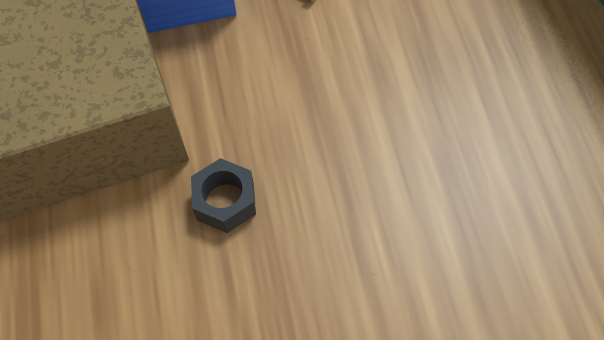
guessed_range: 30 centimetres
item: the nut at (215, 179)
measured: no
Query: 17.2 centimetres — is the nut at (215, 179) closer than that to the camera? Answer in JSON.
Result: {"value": false}
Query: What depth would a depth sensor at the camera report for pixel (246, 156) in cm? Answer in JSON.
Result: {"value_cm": 23.5}
